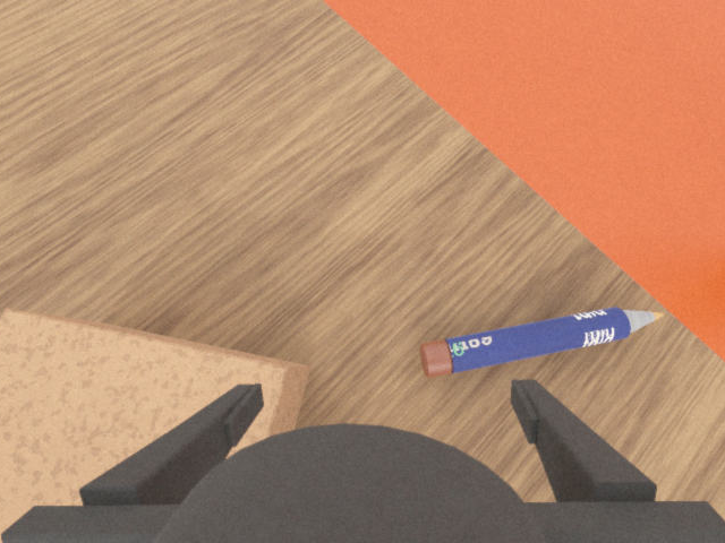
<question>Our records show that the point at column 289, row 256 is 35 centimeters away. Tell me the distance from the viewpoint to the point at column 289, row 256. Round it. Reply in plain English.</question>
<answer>The scene depth at the point at column 289, row 256 is 35 centimeters.</answer>
